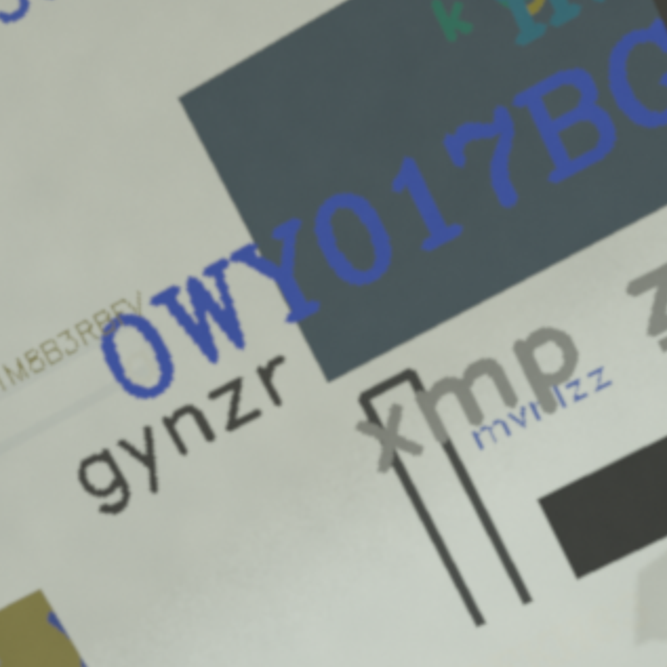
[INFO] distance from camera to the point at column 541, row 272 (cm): 13.8
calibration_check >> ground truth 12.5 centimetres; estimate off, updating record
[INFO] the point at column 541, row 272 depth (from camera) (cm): 12.5
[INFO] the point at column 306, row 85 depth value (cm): 12.2
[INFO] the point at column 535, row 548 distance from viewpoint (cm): 12.8
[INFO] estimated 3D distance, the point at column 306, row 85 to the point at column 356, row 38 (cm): 0.8
